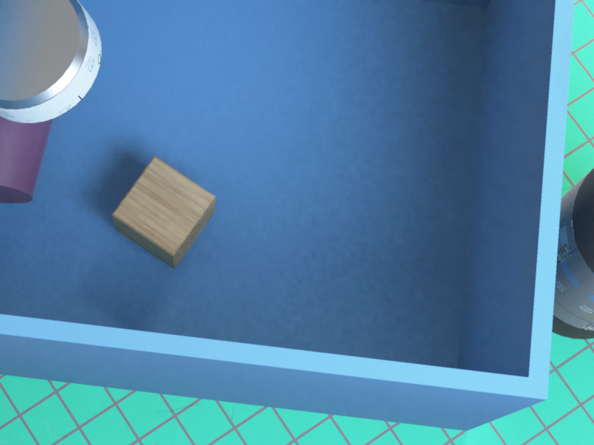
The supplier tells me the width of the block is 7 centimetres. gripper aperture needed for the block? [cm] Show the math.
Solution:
True size ≈ 7.0 cm (as stated)
So the width is 7.0 cm.
